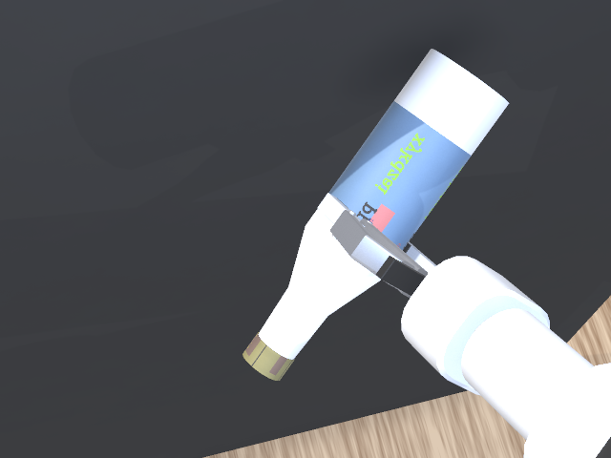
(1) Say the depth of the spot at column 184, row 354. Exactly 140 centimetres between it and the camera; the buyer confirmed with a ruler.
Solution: The camera depth at the spot at column 184, row 354 is 140 centimetres.
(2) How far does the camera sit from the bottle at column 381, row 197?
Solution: The bottle at column 381, row 197 has a depth from the camera of 81.4 centimetres.
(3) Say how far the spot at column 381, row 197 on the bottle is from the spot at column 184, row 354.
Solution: Measured in 3D, the distance from the spot at column 381, row 197 on the bottle to the spot at column 184, row 354 is 64.5 centimetres.
